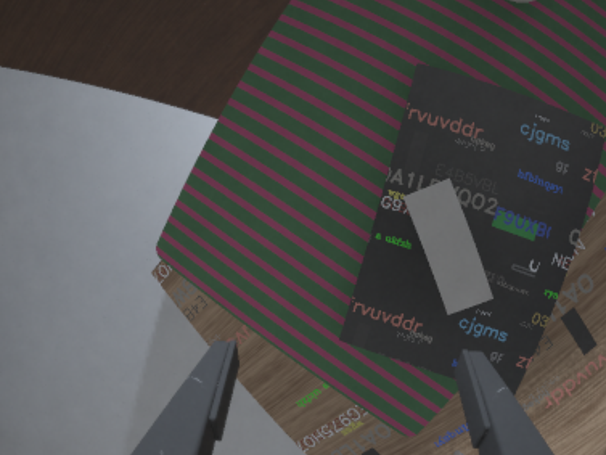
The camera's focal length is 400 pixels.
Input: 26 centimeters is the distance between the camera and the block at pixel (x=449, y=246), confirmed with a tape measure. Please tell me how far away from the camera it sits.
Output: 26 centimeters
